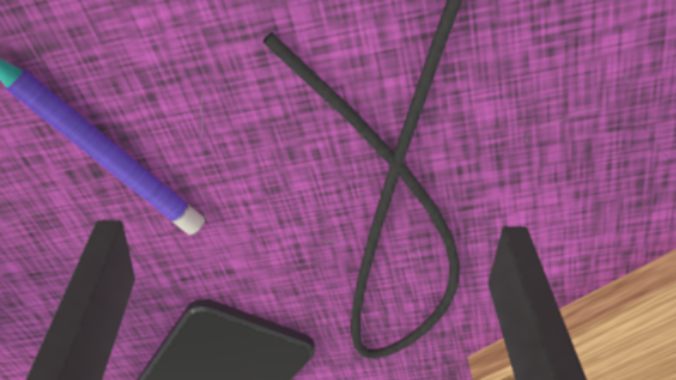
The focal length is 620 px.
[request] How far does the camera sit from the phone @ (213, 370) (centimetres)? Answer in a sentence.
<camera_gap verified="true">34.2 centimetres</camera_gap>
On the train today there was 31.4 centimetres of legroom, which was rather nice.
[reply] That's 34.2 centimetres.
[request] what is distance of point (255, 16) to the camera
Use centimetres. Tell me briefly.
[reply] 21.9 centimetres.
